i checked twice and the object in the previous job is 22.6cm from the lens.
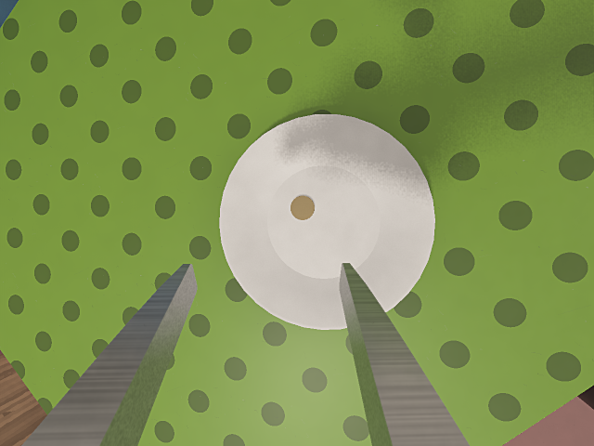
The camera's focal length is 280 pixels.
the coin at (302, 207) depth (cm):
24.9
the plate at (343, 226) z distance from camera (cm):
24.5
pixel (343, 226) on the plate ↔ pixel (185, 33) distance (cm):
24.4
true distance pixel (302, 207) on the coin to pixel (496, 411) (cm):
23.6
